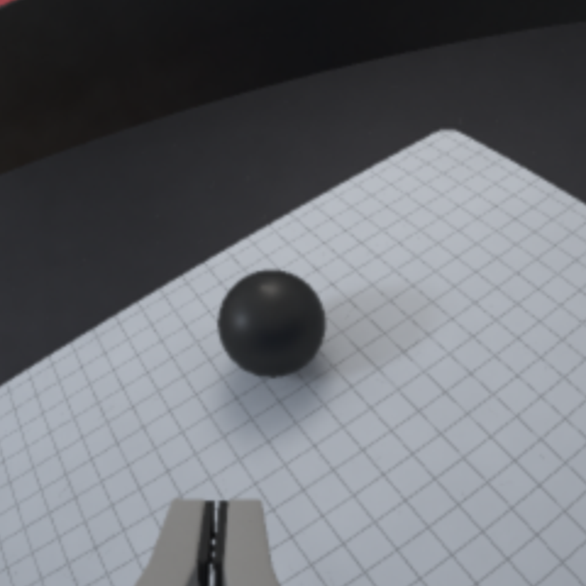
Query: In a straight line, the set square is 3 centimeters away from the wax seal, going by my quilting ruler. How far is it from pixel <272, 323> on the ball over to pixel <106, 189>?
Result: roughly 29 centimeters
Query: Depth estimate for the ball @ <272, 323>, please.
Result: roughly 30 centimeters
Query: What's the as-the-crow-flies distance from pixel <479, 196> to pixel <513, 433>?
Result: roughly 18 centimeters
